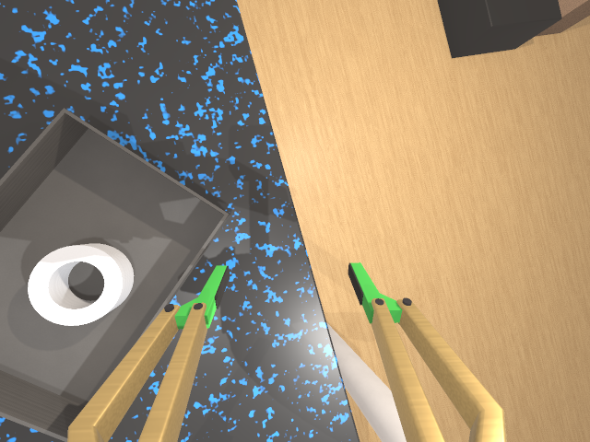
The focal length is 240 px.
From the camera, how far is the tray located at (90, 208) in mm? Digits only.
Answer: 181
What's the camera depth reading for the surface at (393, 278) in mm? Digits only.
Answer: 1229
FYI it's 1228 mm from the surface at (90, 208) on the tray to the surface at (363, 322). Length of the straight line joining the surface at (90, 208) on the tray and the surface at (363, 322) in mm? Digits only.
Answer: 1228
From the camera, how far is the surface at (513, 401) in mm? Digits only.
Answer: 1389
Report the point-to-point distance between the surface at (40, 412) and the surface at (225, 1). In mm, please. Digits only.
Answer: 339
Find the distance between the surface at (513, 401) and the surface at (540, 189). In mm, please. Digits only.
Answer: 1266
